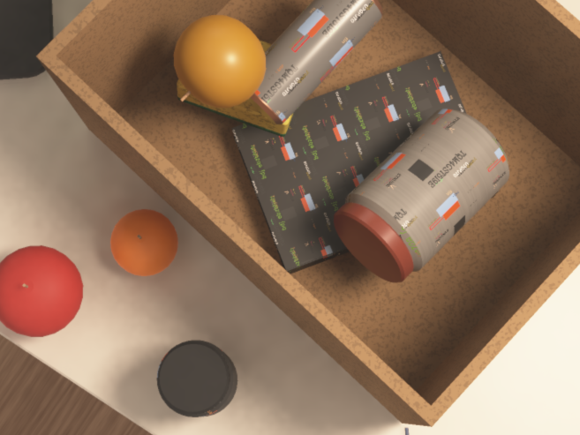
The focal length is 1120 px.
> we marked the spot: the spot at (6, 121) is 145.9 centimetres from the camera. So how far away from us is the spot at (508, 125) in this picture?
145.3 centimetres
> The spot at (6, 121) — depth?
145.9 centimetres
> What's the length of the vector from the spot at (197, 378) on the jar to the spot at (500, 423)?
39.6 centimetres
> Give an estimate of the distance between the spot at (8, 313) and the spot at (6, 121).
27.7 centimetres
